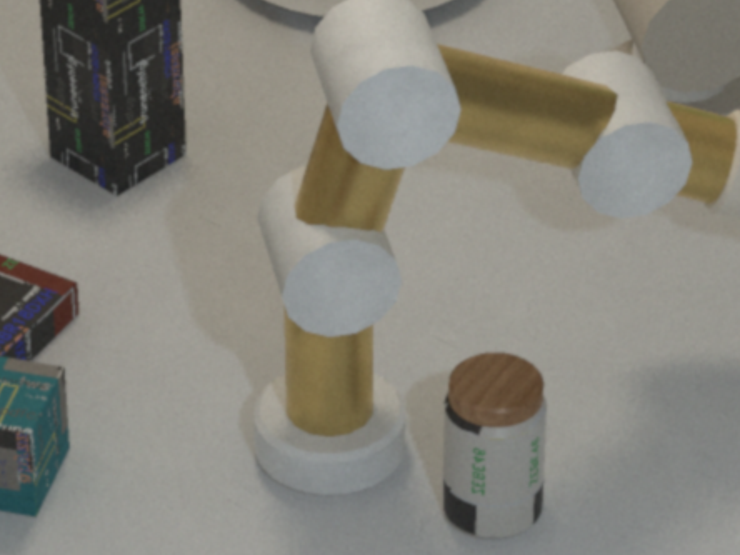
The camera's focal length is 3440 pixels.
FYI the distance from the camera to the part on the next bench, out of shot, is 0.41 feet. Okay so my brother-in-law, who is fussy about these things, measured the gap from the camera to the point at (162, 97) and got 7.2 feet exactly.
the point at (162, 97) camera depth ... 7.2 feet
